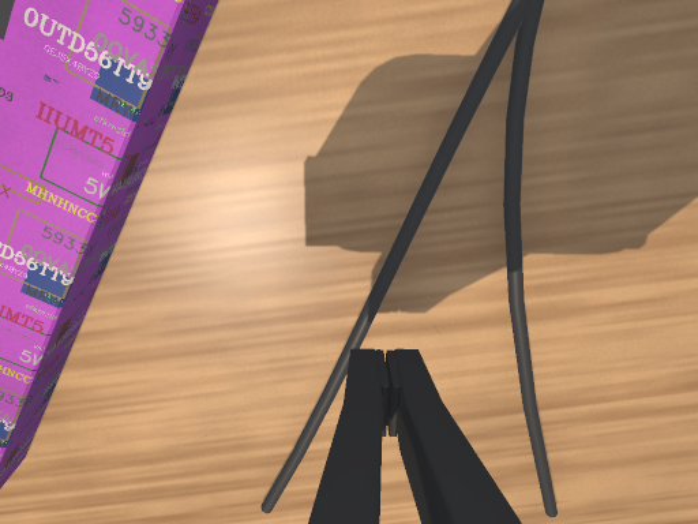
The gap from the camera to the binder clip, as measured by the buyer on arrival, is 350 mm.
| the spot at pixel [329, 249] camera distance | 147 mm |
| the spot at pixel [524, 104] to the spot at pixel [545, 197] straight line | 30 mm |
